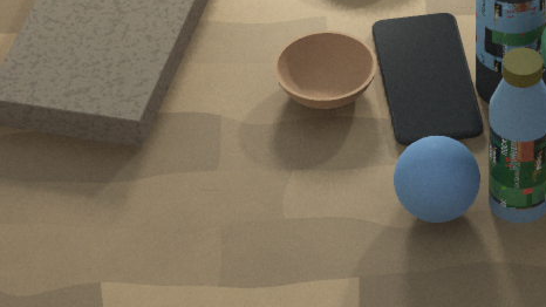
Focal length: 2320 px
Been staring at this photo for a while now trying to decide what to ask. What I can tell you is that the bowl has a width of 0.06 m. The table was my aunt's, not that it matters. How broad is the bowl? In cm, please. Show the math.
True size ≈ 6.0 cm (from the question)
There's nothing to calculate: the width is 6.0 cm.
